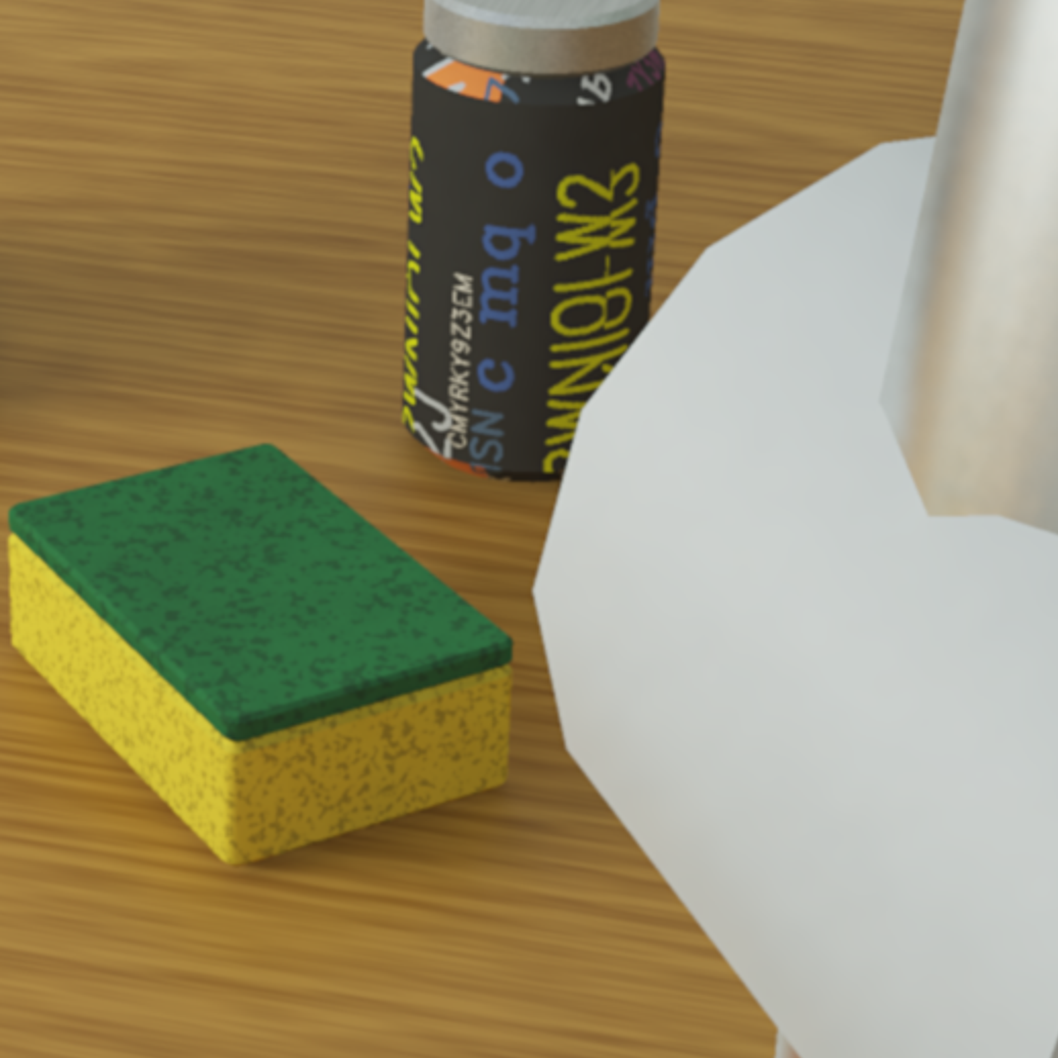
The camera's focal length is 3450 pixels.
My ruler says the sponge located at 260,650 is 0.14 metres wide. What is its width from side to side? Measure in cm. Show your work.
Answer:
Physical size = 14.0 cm (from the question)
Answer: 14.0 cm
